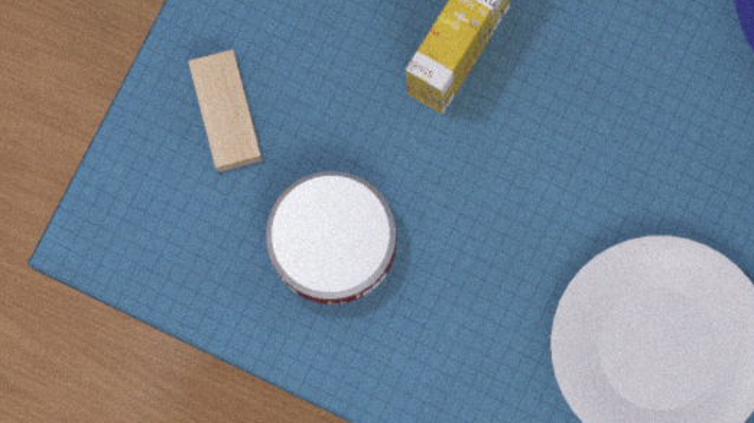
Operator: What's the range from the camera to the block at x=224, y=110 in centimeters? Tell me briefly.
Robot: Looks like 165 centimeters.
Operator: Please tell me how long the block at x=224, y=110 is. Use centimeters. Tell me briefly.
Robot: Probably 8 centimeters.
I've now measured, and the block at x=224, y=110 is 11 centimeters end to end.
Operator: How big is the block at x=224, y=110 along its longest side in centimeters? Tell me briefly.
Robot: From what you told me, 11 centimeters.
